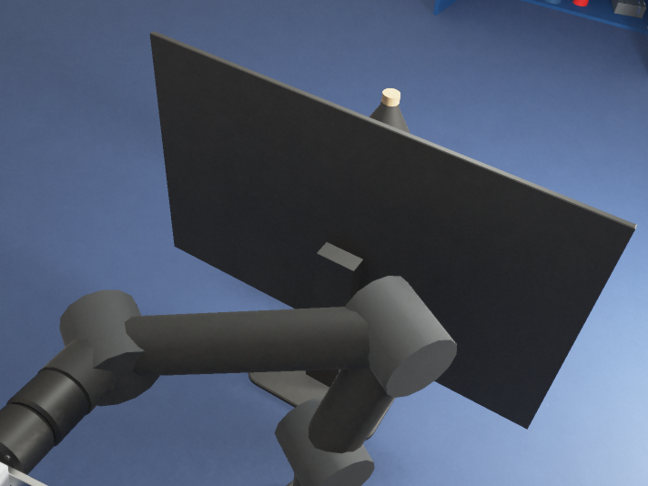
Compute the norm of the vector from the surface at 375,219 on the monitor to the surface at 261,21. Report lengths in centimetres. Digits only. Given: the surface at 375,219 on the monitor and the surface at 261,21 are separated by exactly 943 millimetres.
94.3
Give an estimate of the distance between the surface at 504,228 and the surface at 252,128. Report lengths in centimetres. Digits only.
24.5
